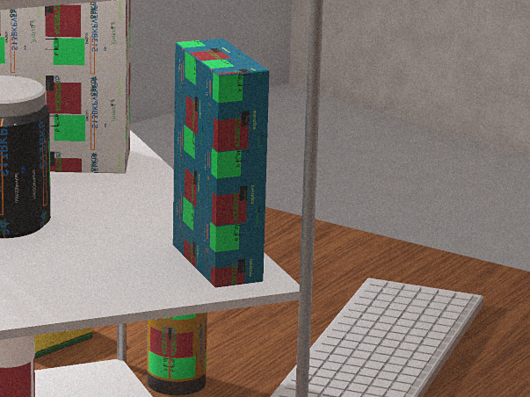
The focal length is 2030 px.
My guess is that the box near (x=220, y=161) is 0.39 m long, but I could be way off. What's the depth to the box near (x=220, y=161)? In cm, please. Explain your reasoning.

Real size ≈ 19.5 cm
Edge pixels: (219, 286), (222, 38)
Apparent size = sqrt((222 - 219)^2 + (286 - 38)^2) = 248 px
Distance from the camera = focal length * real size / apparent size = 2030 * 19.5 / 248 = 159.6 cm
